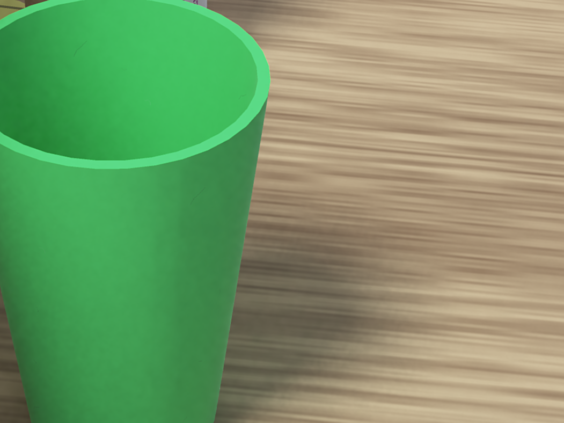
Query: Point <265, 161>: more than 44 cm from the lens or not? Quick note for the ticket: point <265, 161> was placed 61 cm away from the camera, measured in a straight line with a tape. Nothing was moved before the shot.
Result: Yes
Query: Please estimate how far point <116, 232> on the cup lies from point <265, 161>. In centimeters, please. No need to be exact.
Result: About 20 cm
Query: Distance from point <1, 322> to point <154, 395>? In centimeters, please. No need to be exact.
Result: About 9 cm
